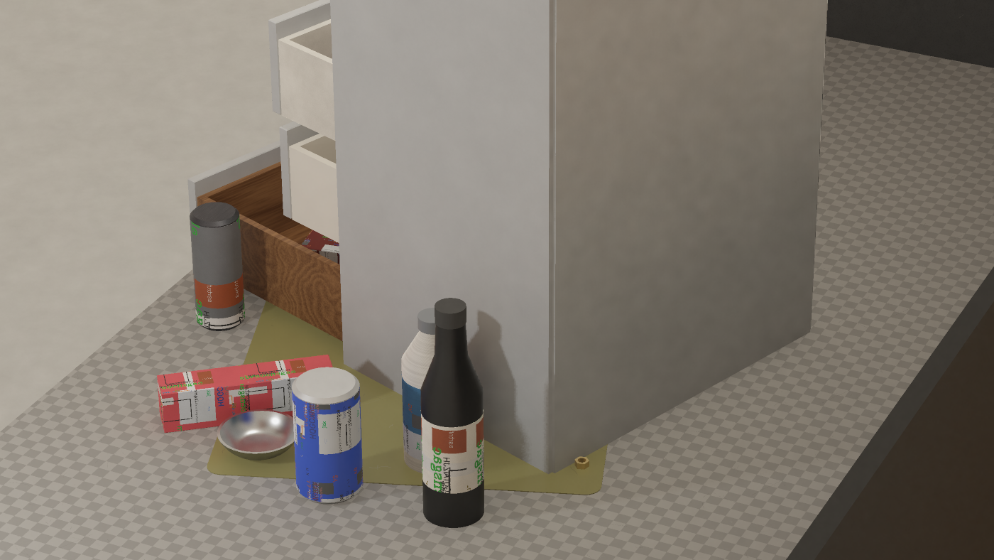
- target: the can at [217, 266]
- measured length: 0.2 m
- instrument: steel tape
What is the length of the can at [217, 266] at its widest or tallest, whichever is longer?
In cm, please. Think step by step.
True size ≈ 20.0 cm (from the question)
So the length is 20.0 cm.
